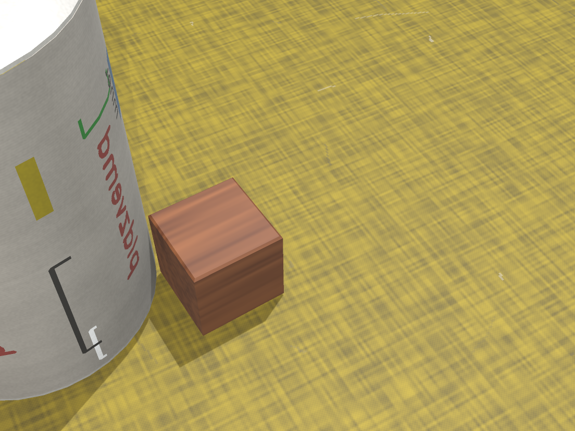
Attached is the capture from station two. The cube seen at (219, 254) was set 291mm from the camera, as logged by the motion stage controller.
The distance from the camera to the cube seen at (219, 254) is 291mm.
